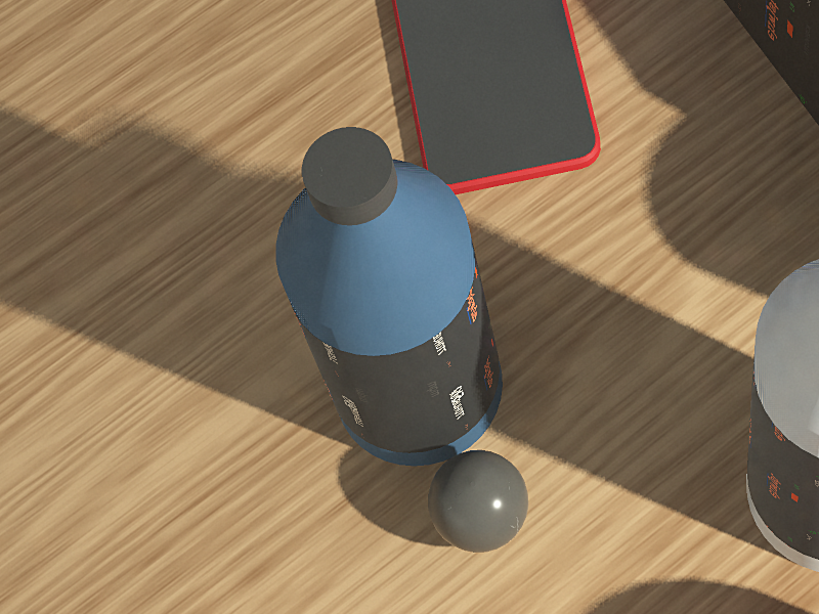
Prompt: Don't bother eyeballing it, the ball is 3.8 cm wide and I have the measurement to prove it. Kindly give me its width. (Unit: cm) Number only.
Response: 3.8

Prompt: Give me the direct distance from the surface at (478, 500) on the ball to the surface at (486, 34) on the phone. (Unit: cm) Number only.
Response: 23

